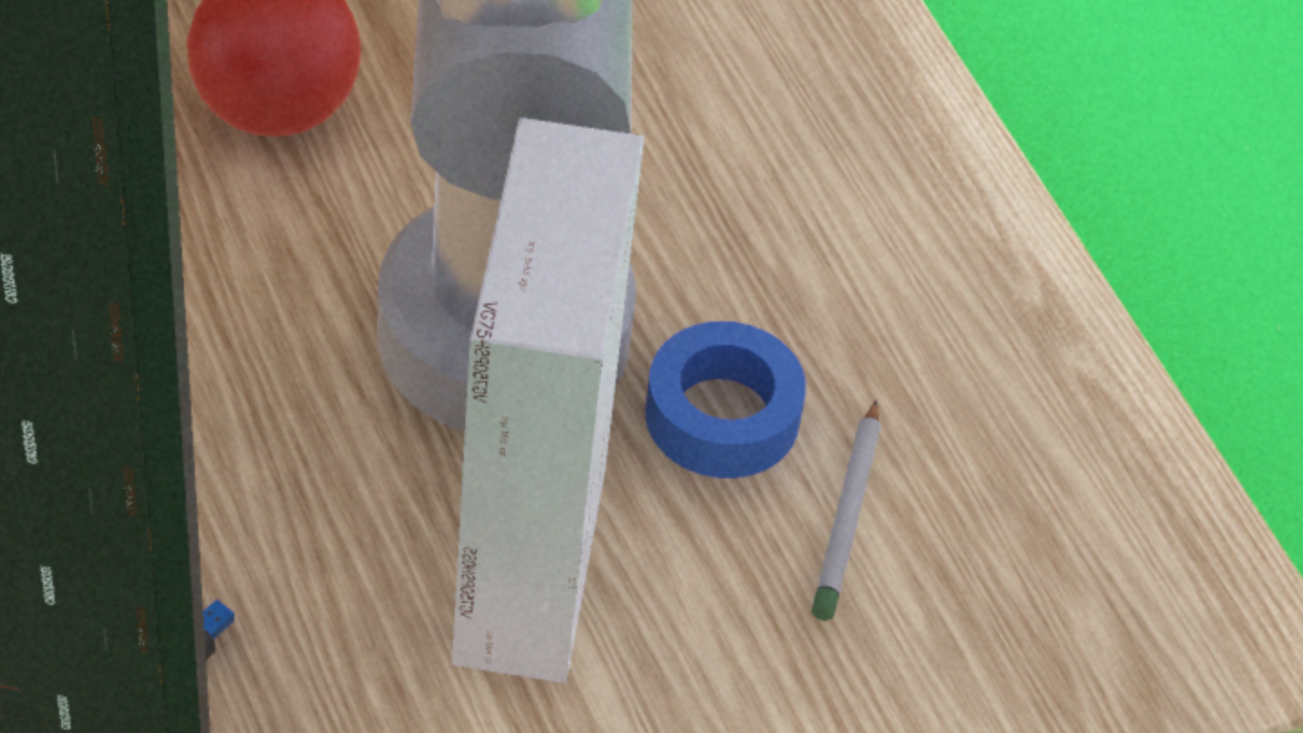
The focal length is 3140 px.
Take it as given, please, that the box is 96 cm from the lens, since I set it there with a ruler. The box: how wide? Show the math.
Distance from the camera = 96.0 cm (given)
Opposite edges: (467, 391), (611, 408)
Size in the image = √((611 − 467)² + (408 − 391)²) = 145 px
True size = distance from the camera × size in the image ÷ focal length = 96.0 × 145 ÷ 3140 = 4.4 cm
